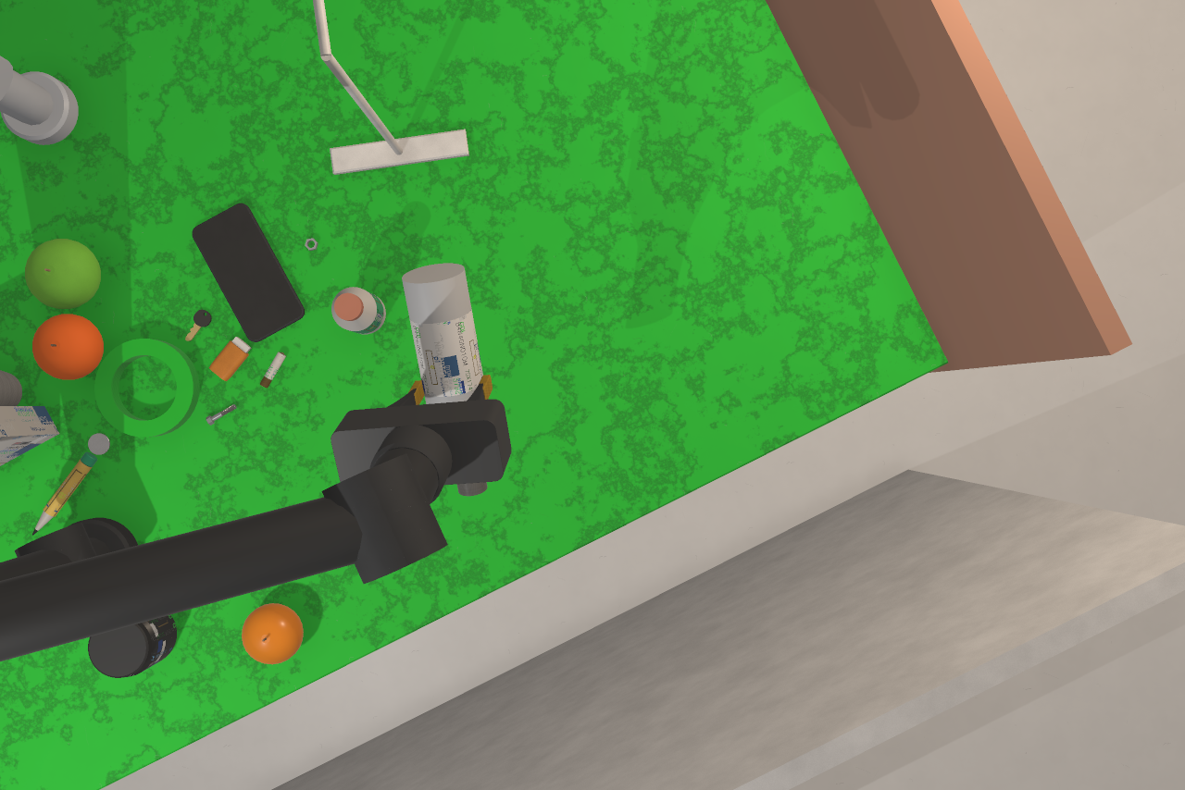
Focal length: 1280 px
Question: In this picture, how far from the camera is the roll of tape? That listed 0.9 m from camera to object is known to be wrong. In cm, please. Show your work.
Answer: Actual span ~ 12.1 cm
Edges: (94, 388), (199, 388)
Apparent span = 199 - 94 = 105 px
Depth = focal length * actual span / apparent span = 1280 * 12.1 / 105 = 147.5 cm
